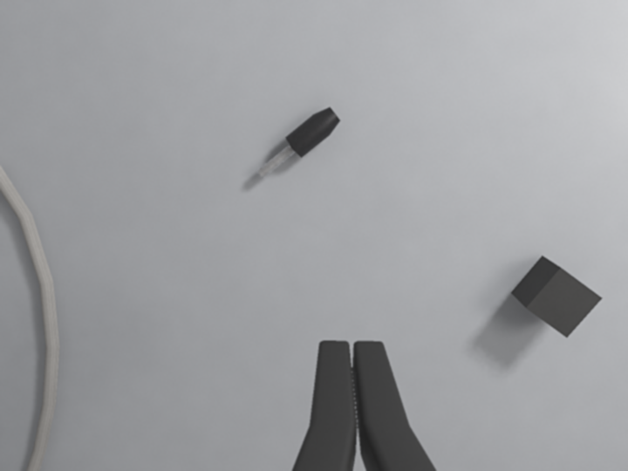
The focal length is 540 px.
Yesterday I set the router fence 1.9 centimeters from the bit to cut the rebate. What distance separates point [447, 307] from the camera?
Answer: 23.2 centimeters.
